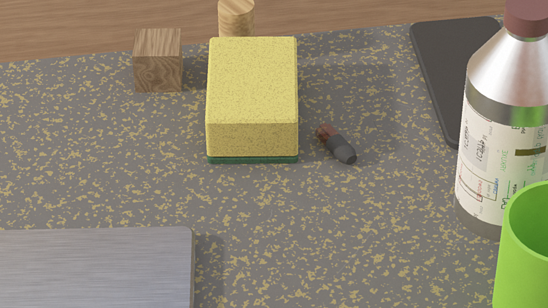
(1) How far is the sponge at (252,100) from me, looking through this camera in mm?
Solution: ~1001 mm
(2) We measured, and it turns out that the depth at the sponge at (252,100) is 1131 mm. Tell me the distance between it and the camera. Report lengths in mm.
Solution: 1131 mm
